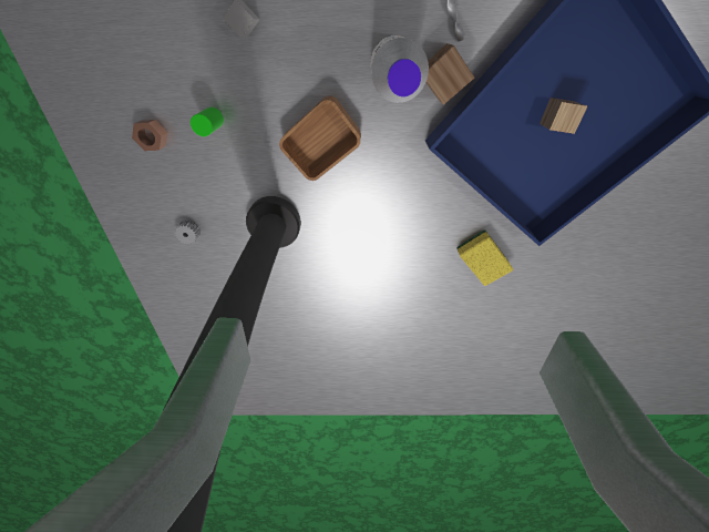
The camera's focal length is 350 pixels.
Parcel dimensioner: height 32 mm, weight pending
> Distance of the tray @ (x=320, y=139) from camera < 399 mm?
No.
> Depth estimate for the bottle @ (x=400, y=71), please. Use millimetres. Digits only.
315
